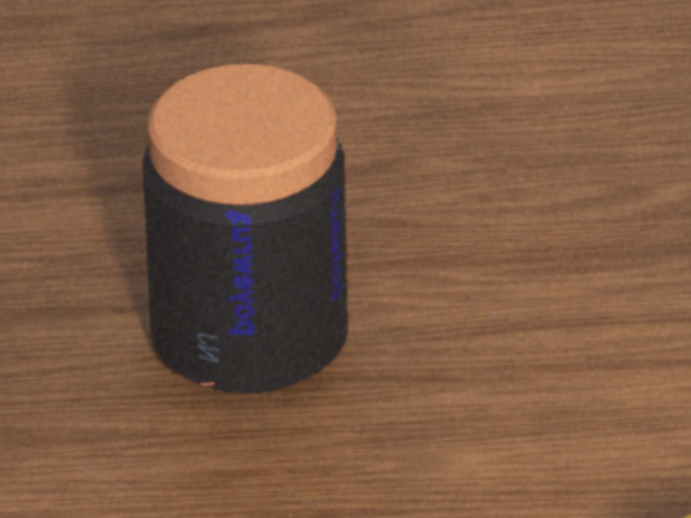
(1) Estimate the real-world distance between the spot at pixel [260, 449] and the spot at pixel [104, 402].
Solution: Approximately 0.06 m
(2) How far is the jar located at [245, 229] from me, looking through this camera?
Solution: Approximately 1.98 m
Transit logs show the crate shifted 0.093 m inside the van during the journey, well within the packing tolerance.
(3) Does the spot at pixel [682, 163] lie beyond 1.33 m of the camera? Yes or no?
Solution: Yes
